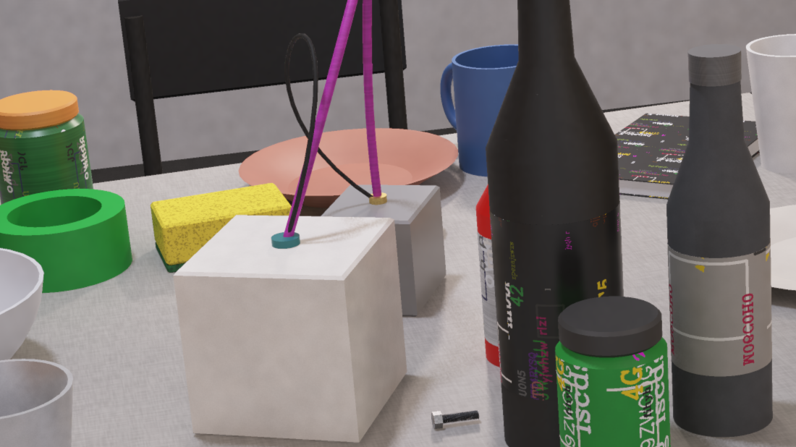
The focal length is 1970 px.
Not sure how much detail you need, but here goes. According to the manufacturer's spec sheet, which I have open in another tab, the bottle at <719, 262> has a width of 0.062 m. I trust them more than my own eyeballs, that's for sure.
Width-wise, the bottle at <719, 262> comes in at 0.062 m.
